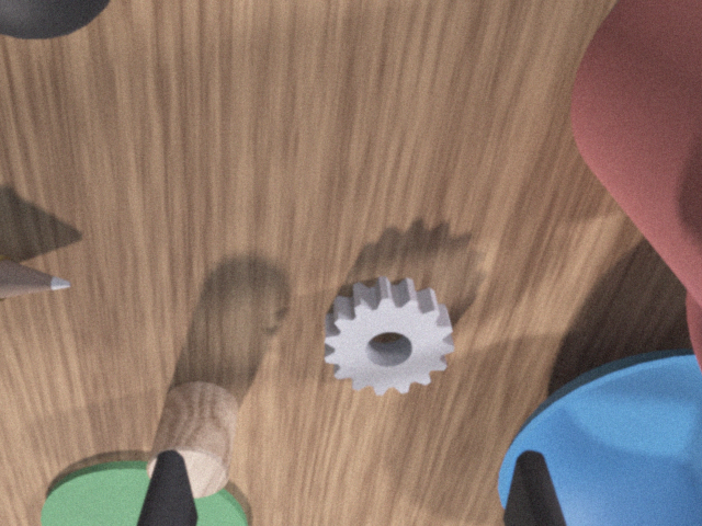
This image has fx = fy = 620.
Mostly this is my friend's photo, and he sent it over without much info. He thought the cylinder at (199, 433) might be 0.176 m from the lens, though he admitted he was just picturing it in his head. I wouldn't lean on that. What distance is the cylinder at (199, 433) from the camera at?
around 0.202 m

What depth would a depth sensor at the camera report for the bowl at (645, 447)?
around 0.246 m

